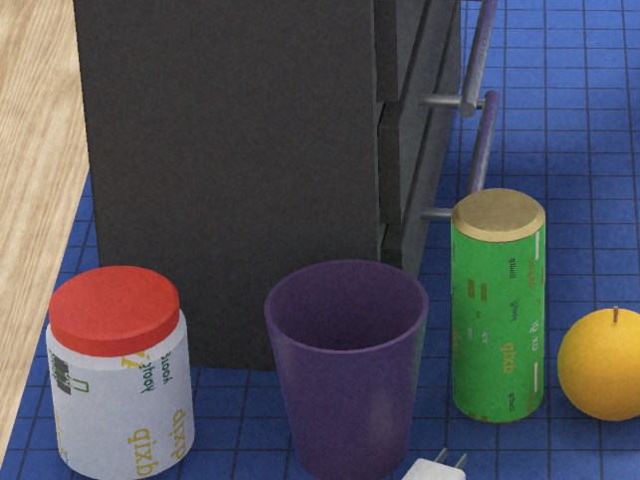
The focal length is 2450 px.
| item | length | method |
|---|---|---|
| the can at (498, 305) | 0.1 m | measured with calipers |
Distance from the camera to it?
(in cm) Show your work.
True size ≈ 10.0 cm (from the question)
Edge pixels: (498, 188), (498, 423)
Apparent size = 423 - 188 = 235 px
Distance from the camera = focal length · true size / apparent size = 2450 · 10.0 / 235 = 104.3 cm
